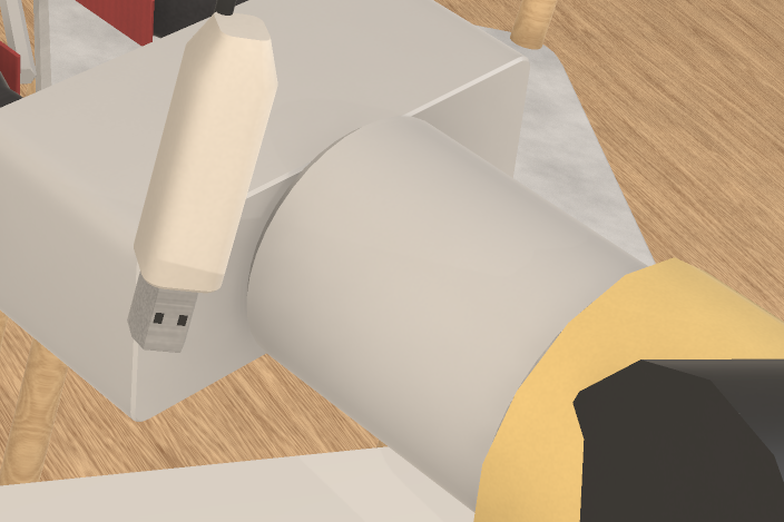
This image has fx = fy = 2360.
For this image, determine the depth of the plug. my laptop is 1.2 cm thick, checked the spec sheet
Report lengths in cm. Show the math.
Actual size ~ 1.4 cm
Edges: (152, 170), (246, 195)
Size in the image = sqrt((246 - 152)**2 + (195 - 170)**2) = 97 px
Depth = focal length * actual size / size in the image = 2360 * 1.4 / 97 = 34.1 cm
